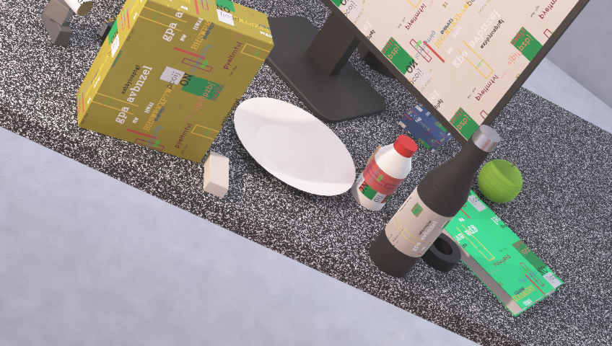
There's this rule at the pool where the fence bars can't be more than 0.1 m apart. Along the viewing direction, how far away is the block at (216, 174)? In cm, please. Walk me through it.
Physical size ≈ 3.0 cm
Endpoints: (204, 174), (228, 174)
Size in pixels = 228 − 204 = 24 px
Focal length ≈ 1210 px
Distance from the camera = focal length × physical size / size in pixels = 1210 × 3.0 / 24 = 151.2 cm
